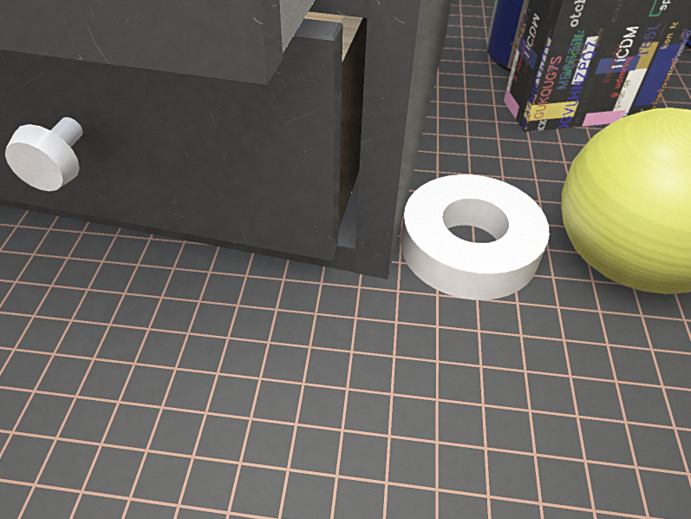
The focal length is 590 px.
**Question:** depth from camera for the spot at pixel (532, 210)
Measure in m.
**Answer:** 0.29 meters

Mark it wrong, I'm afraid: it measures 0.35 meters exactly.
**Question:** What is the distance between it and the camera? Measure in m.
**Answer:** 0.35 meters

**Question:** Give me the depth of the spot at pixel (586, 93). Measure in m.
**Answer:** 0.42 meters

